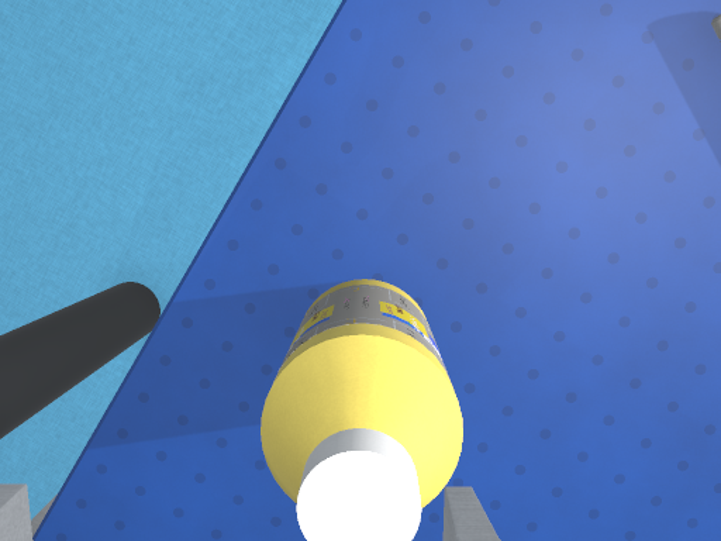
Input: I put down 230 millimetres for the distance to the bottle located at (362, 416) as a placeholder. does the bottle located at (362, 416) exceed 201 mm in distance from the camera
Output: nope
